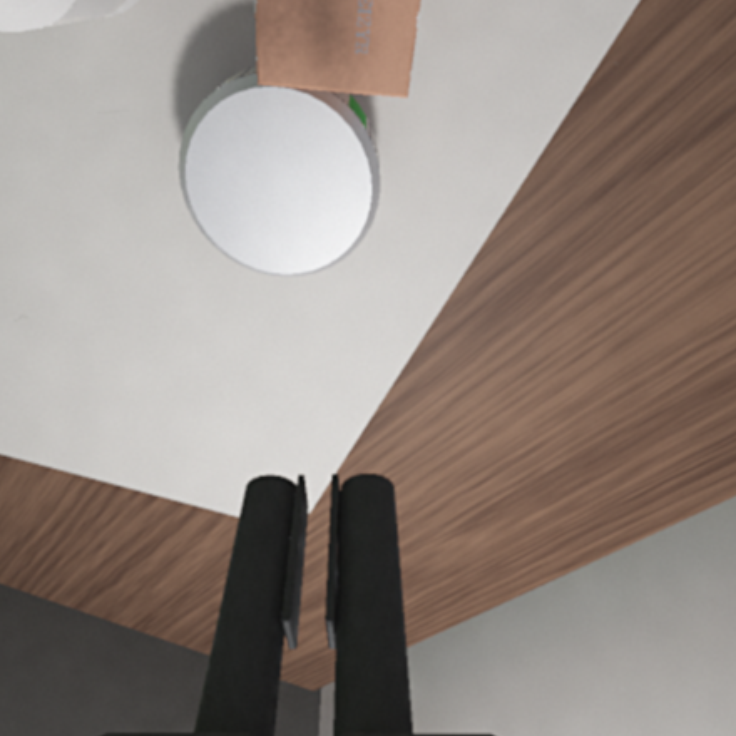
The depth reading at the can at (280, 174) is 20.4 centimetres.
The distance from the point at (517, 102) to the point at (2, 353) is 31.9 centimetres.
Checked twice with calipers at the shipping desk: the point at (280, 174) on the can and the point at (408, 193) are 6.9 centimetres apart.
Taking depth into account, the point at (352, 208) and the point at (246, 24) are 8.3 centimetres apart.
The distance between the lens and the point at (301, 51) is 13.7 centimetres.
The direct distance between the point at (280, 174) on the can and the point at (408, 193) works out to 6.9 centimetres.
